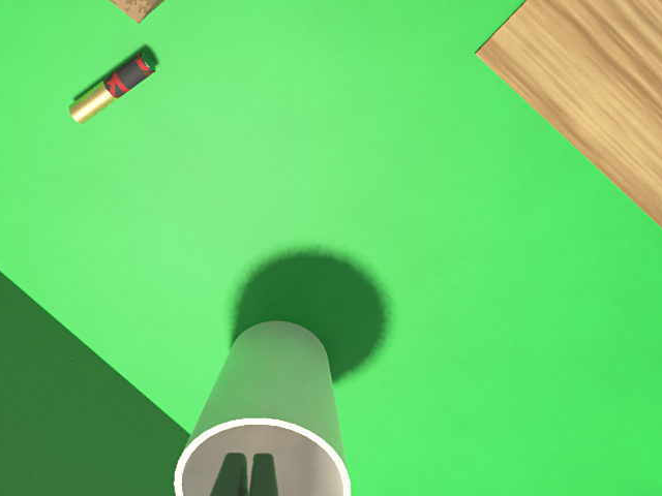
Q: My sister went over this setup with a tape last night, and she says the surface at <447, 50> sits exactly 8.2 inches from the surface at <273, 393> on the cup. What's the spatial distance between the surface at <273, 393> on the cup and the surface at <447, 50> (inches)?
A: 8.2 inches
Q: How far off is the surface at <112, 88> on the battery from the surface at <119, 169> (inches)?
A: around 2.1 inches
